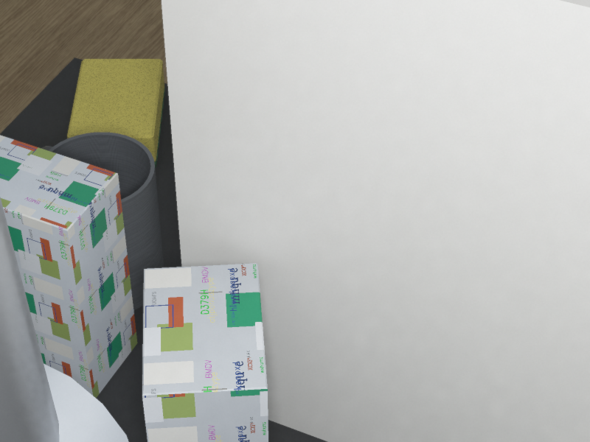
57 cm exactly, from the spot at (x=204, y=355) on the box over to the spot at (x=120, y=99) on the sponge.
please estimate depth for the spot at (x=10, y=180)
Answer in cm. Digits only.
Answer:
115.8
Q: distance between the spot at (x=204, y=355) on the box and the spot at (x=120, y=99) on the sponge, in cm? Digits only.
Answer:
57
